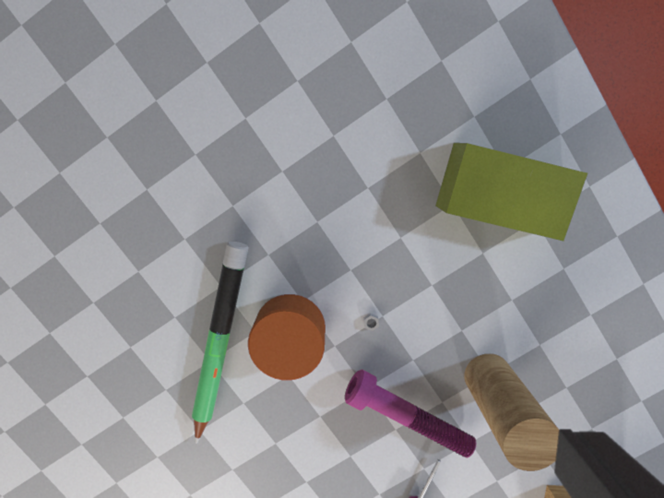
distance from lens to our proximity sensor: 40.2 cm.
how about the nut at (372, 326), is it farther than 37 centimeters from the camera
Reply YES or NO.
NO
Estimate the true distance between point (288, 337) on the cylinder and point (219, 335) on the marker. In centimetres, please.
5
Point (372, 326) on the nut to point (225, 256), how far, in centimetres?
10.7
